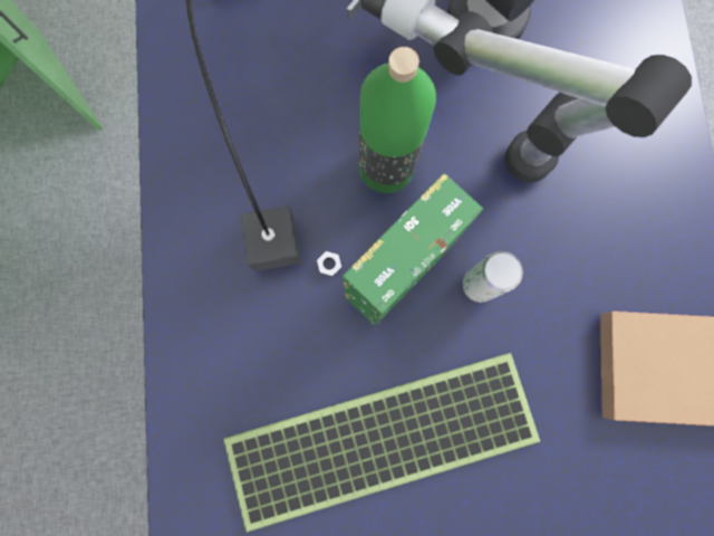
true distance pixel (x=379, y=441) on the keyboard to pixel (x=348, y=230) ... 32 cm
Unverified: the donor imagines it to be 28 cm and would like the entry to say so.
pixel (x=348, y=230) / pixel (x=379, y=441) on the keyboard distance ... 32 cm
